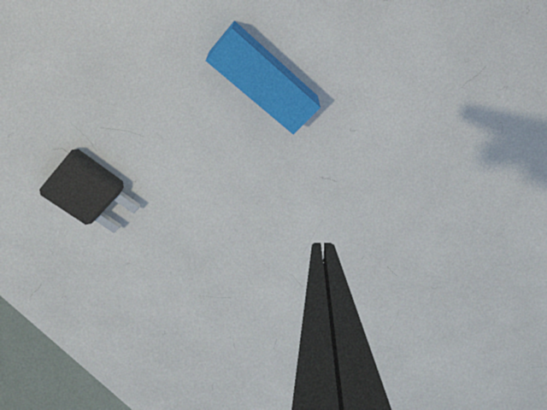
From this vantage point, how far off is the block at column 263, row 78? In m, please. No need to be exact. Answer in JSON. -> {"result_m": 0.26}
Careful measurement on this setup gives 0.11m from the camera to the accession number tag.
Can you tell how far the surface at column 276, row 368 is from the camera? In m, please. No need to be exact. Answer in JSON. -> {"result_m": 0.41}
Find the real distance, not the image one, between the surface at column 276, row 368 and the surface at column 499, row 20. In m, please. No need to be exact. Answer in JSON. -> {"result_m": 0.31}
